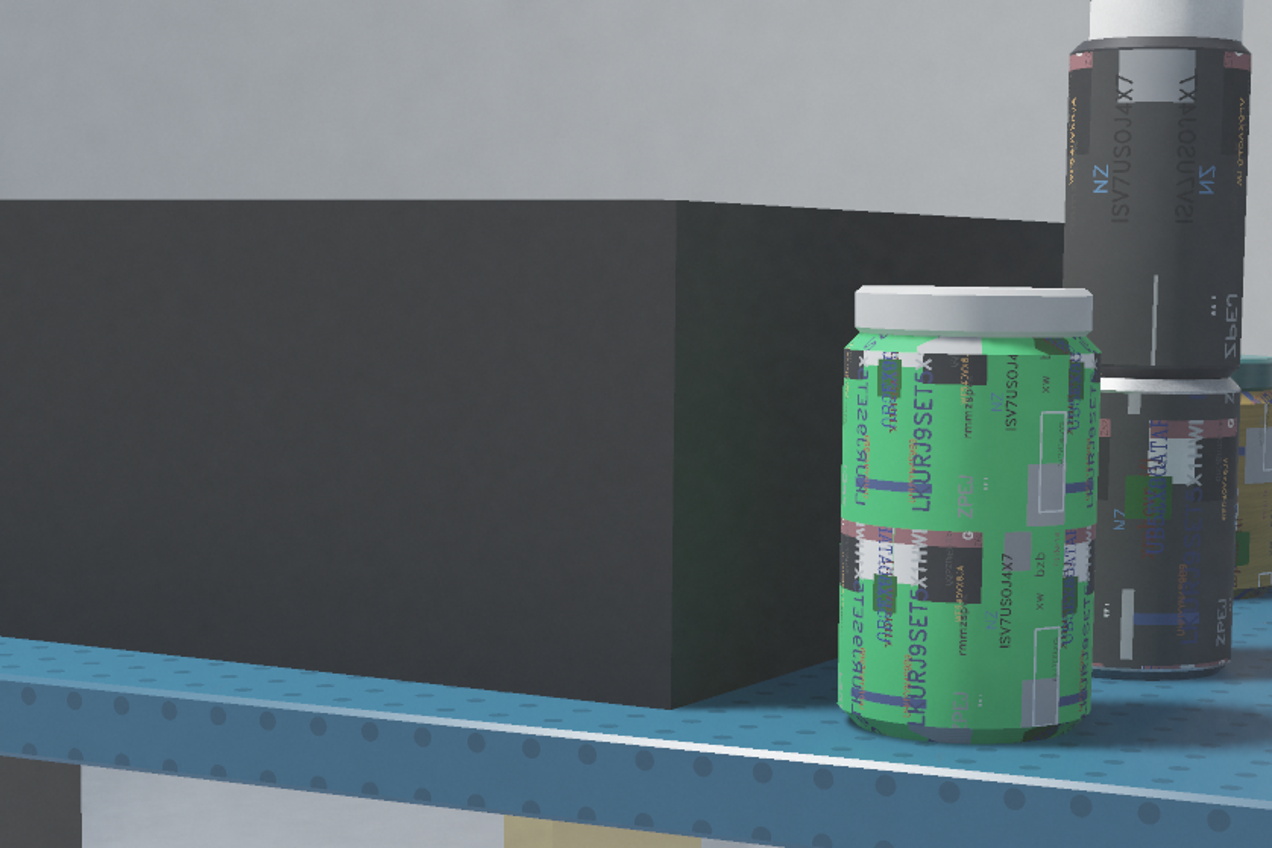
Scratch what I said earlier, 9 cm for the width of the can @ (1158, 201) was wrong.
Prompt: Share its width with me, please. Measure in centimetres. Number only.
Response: 6.4

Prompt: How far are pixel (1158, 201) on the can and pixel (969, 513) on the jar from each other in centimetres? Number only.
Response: 18.1

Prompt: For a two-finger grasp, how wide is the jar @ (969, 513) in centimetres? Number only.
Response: 8.1

